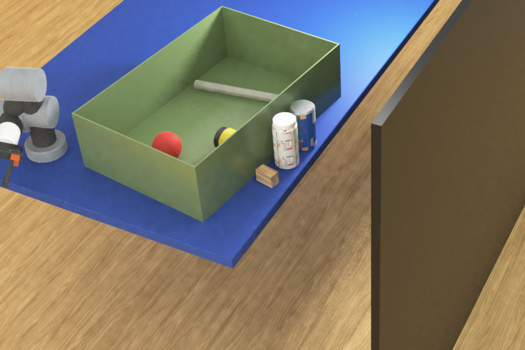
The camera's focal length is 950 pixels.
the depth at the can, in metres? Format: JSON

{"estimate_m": 2.39}

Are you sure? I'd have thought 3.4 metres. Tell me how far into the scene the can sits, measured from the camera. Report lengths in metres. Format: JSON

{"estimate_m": 2.39}

